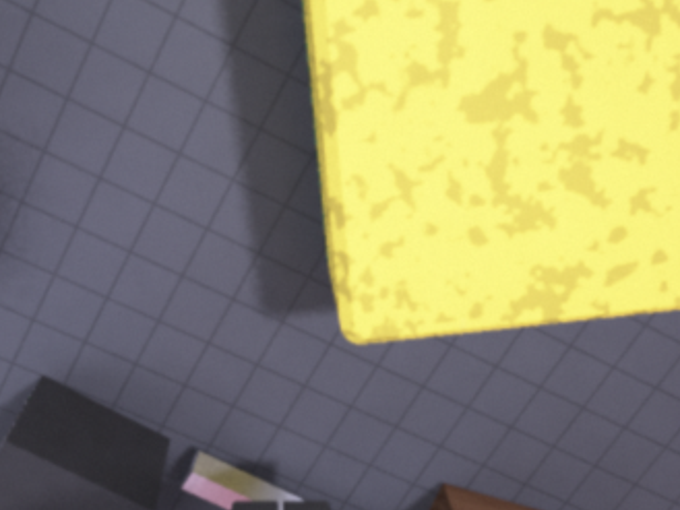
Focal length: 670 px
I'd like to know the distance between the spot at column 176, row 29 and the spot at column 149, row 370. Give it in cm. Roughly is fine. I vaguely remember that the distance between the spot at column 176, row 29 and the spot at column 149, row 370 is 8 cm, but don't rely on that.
7 cm
